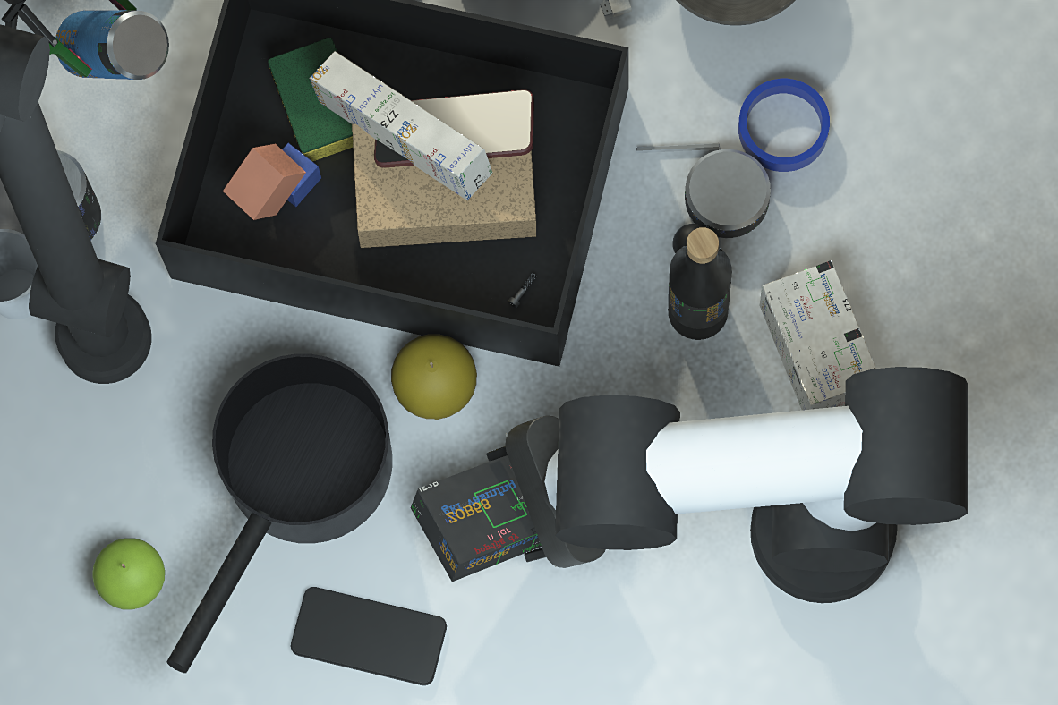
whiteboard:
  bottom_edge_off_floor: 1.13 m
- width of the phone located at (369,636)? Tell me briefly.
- That'd be about 0.07 m.
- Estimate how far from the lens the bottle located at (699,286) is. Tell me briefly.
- Roughly 3.34 m.
